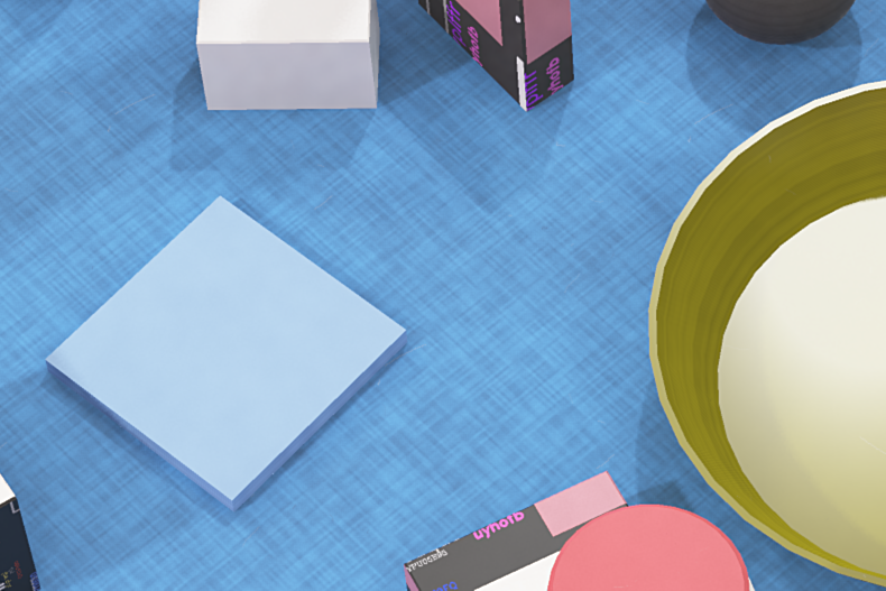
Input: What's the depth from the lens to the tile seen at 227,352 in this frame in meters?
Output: About 1.79m
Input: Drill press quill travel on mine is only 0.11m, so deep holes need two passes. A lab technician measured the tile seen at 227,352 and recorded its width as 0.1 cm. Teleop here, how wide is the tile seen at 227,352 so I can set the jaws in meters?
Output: Roughly 0.1m. The 0.1 cm figure must have the wrong number or unit.
